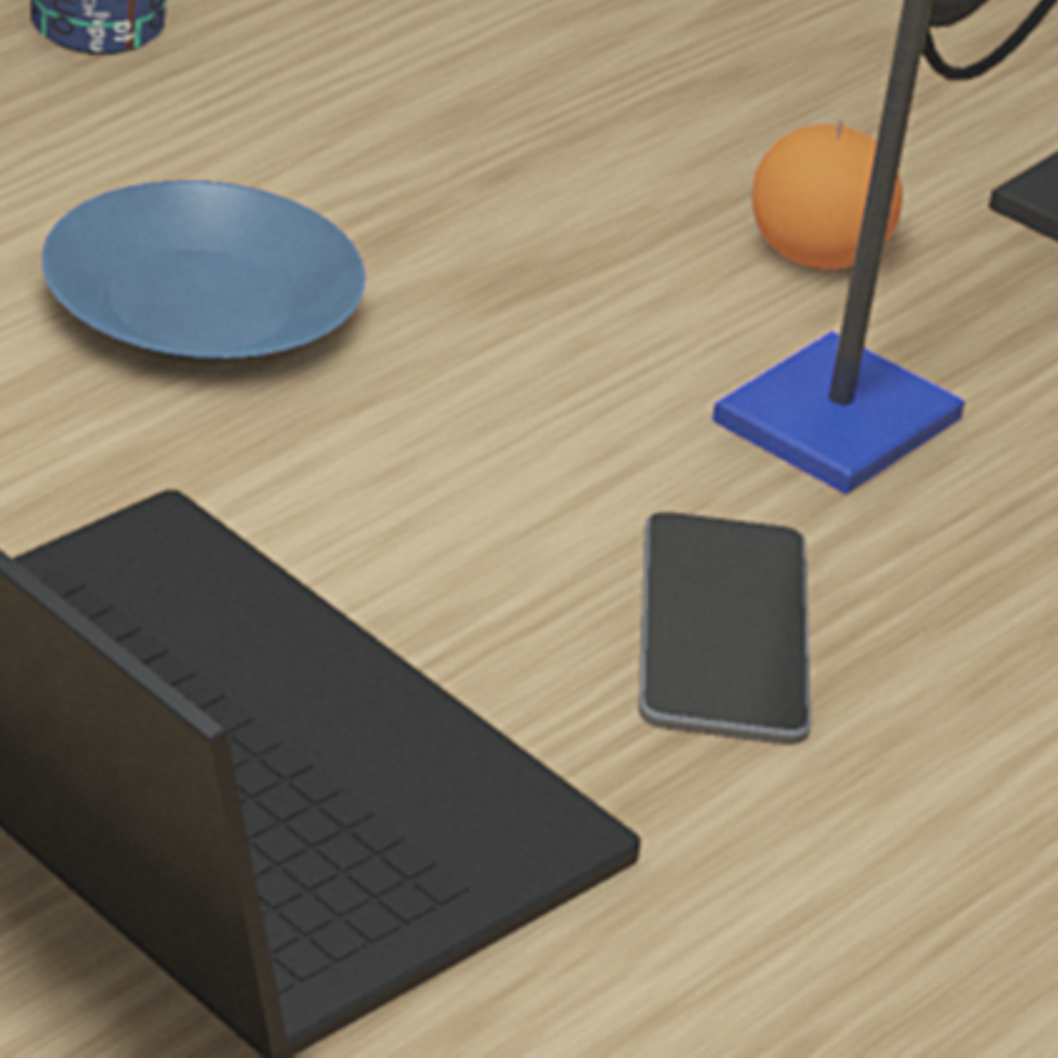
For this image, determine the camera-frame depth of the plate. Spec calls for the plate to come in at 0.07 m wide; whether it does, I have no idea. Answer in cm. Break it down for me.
Actual size ~ 16.1 cm
Edges: (43, 270), (363, 270)
Apparent size = 363 - 43 = 320 px
Focal length ~ 3920 px
Depth = focal length * actual size / apparent size = 3920 * 16.1 / 320 = 197.2 cm
